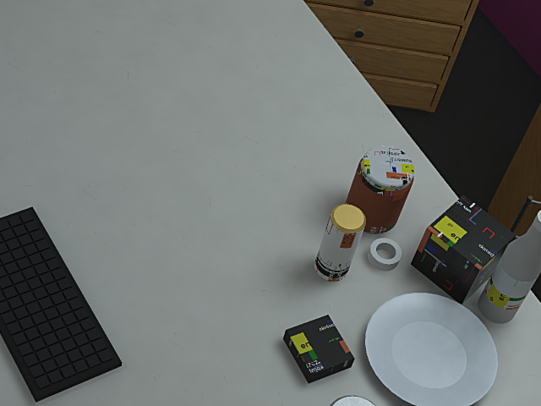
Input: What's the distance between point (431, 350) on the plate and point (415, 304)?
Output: around 0.08 m
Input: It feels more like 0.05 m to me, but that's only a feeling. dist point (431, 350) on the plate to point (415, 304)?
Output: around 0.08 m
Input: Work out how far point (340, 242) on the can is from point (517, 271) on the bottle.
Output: around 0.26 m
